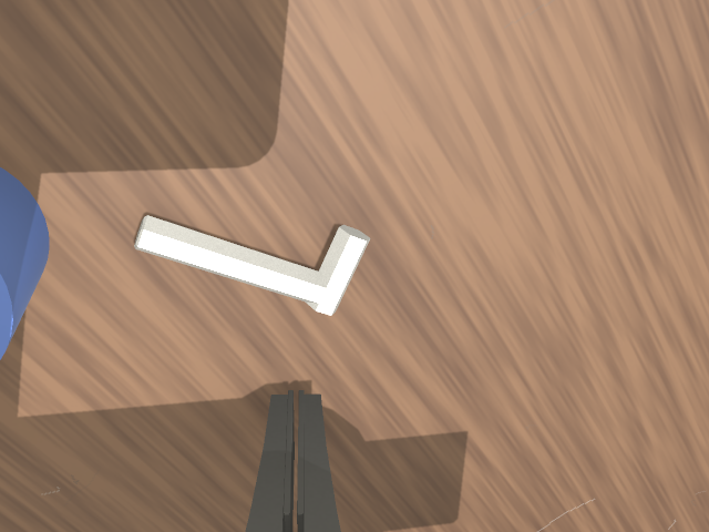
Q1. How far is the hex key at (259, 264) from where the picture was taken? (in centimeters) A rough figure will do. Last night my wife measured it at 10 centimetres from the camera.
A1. 10 centimetres

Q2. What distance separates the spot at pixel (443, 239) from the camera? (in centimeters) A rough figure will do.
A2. 11 centimetres

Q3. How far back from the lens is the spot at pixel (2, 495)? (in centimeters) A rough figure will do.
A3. 11 centimetres

